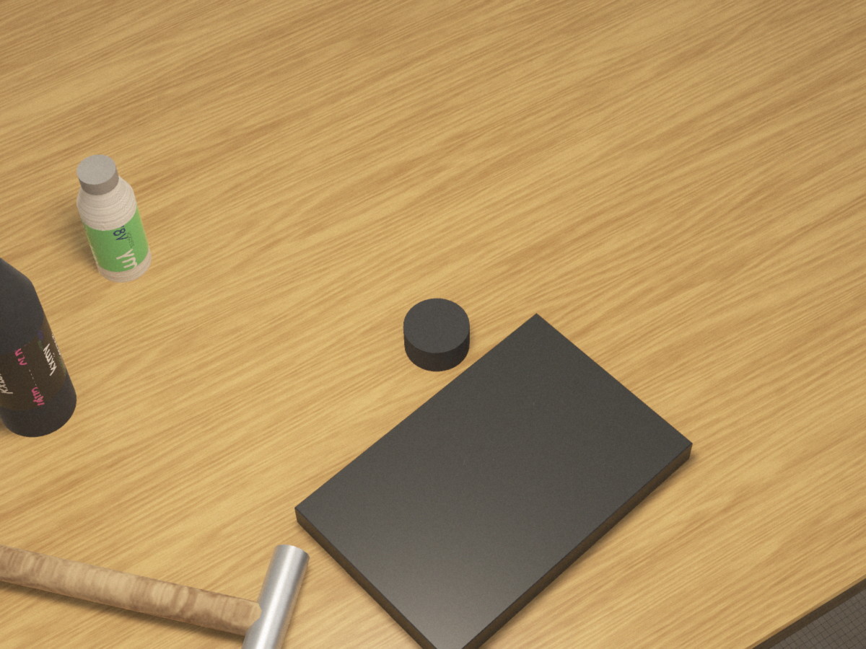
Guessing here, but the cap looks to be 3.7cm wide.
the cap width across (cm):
5.1
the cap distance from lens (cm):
120.4
